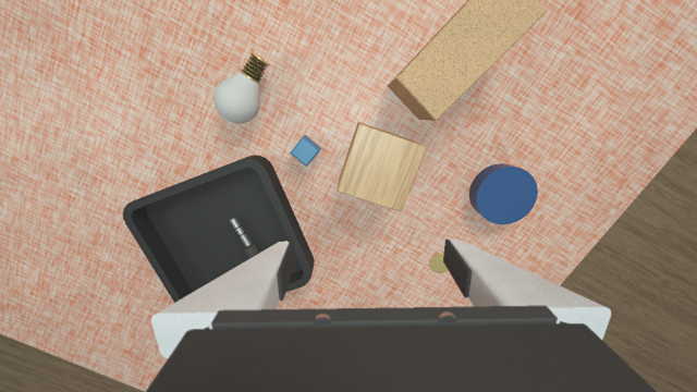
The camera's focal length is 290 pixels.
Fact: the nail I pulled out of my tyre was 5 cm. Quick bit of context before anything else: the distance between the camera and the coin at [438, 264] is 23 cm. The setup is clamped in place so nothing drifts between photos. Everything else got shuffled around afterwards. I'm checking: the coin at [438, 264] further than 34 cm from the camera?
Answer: no
